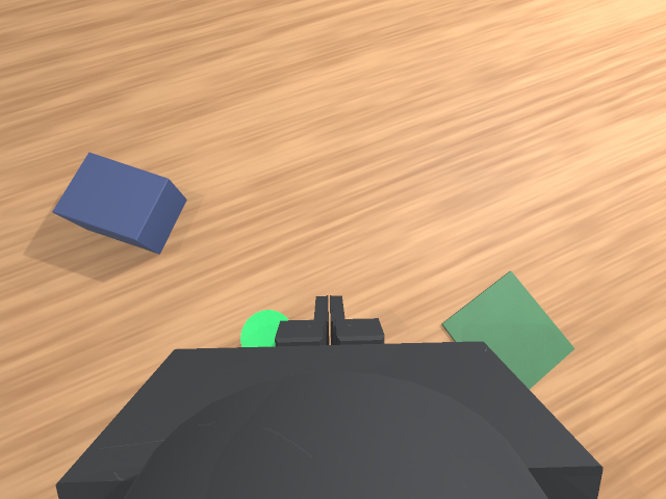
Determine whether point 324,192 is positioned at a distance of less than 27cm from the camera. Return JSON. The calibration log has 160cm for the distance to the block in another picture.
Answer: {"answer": true}
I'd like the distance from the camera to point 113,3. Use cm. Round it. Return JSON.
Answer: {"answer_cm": 27}
